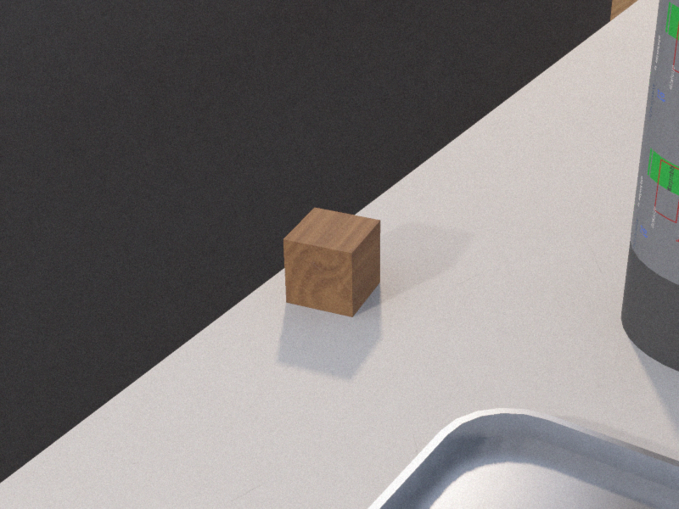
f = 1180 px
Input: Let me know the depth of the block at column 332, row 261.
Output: It's roughly 52.1 cm from the lens.
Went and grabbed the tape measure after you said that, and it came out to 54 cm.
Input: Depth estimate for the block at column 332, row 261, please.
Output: The depth is 54 cm.
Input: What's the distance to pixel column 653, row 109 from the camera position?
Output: 48.1 cm.
